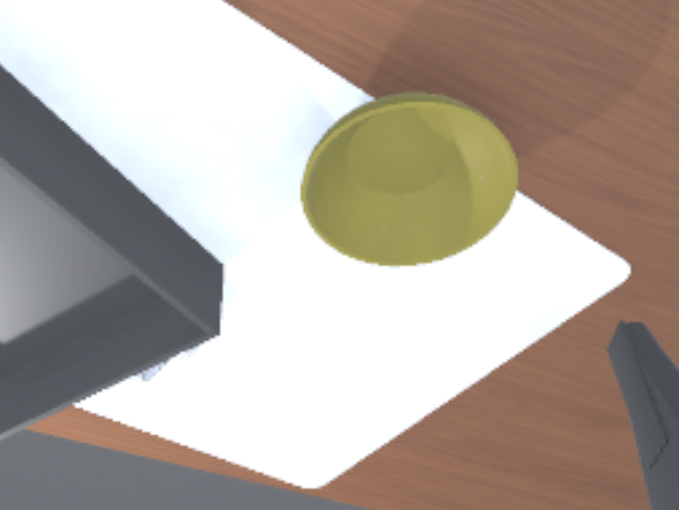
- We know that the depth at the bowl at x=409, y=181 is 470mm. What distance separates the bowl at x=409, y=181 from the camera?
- 470mm
